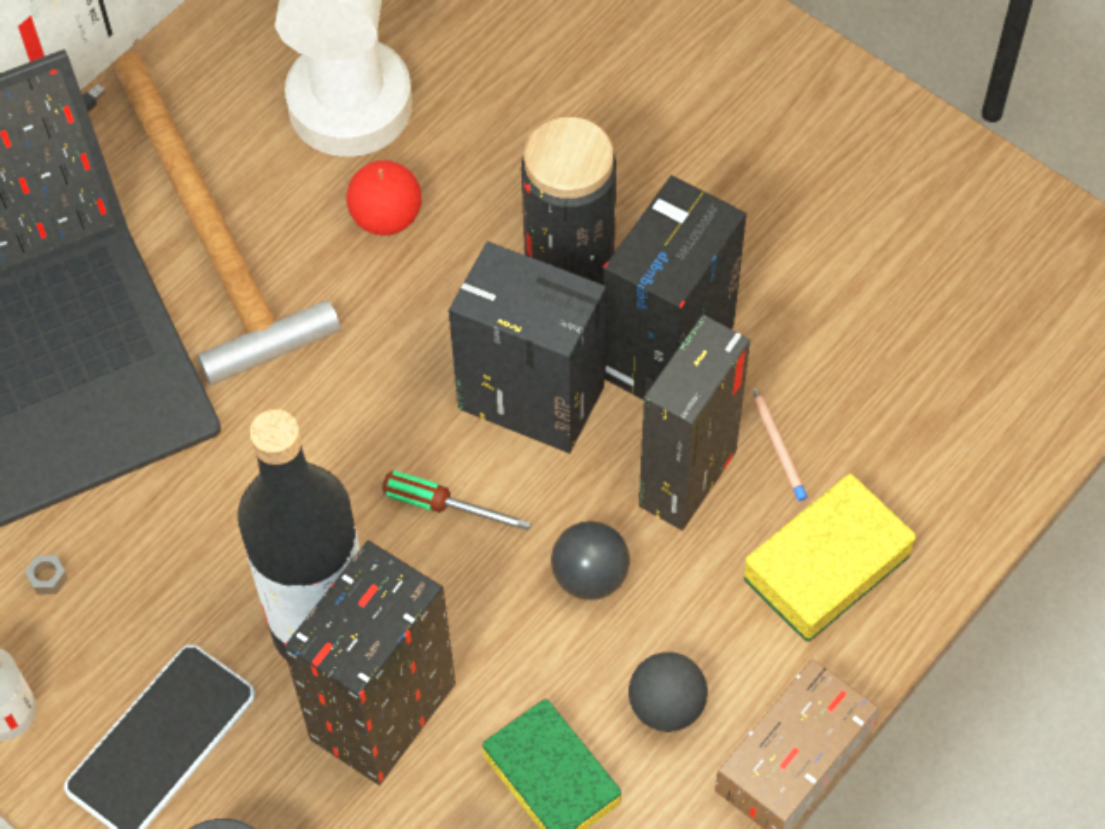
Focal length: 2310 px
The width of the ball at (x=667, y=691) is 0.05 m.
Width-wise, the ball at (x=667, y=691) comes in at 0.05 m.
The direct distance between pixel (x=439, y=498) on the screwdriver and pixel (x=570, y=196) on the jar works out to 0.22 m.
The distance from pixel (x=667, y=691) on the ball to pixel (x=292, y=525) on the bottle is 0.27 m.
